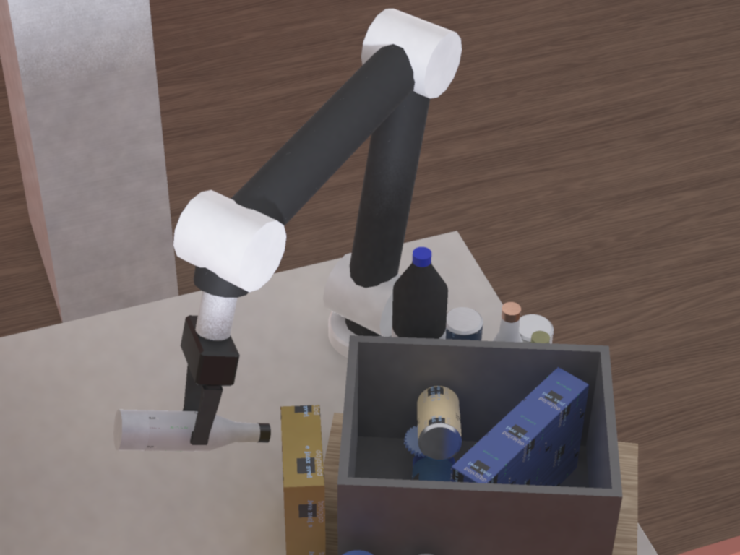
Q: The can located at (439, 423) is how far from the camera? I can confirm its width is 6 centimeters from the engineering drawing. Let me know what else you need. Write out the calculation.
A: Real size = 6.0 cm (from the question)
Edges: (418, 423), (460, 422)
Size in the image = √((460 − 418)² + (423 − 422)²) = 42 px
Focal length ≈ 1570 px
Depth = focal length × real size / size in the image = 1570 × 6.0 / 42 = 224.3 cm
